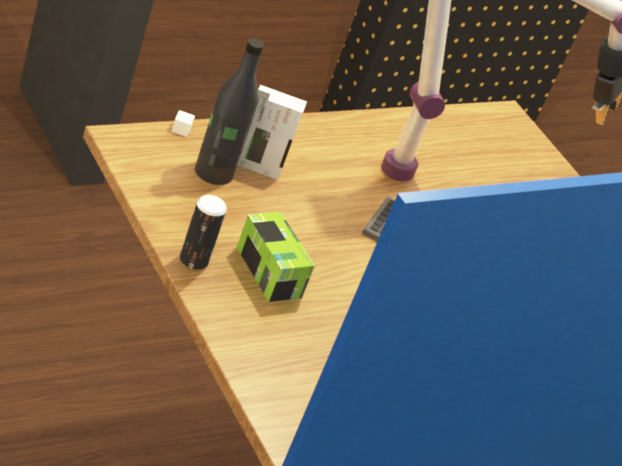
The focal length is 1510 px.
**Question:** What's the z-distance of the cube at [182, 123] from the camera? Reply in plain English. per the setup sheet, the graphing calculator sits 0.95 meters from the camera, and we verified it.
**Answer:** Roughly 2.92 meters from the viewpoint.

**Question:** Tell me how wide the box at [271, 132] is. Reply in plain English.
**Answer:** Around 0.08 meters, I'd say.

